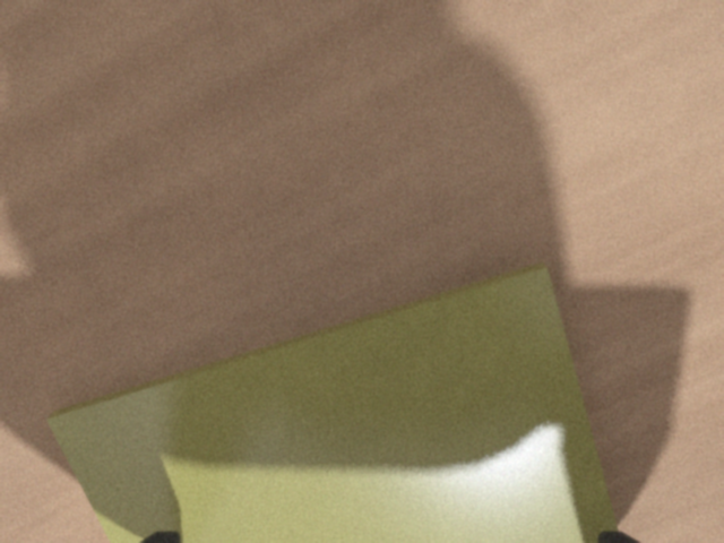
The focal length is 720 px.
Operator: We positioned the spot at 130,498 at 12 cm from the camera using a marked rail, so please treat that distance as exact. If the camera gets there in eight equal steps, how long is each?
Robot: 1.5 cm
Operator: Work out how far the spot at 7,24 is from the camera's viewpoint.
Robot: Approximately 10 cm
